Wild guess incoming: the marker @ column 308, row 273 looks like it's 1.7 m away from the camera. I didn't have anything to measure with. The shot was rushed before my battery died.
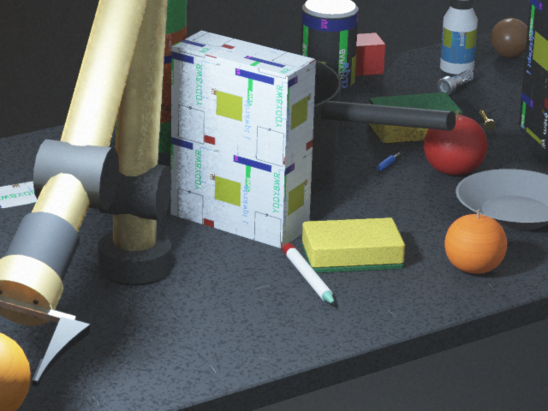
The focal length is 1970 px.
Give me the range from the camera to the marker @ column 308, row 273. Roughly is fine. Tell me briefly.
The range from the camera to the marker @ column 308, row 273 is 2.1 m.
